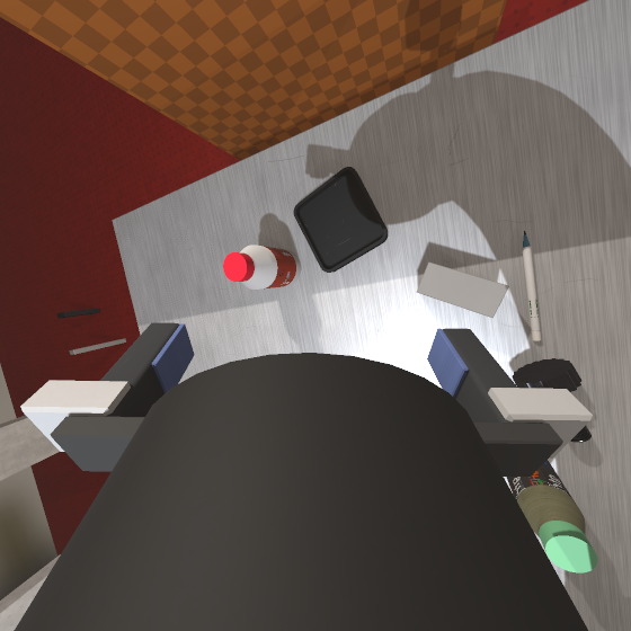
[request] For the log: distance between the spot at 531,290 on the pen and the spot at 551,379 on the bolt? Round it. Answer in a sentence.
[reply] That's roughly 9cm.
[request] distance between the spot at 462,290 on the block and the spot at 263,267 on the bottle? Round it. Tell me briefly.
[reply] approx 20cm
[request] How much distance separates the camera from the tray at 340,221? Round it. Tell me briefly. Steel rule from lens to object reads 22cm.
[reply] Based on your figure, 22cm.
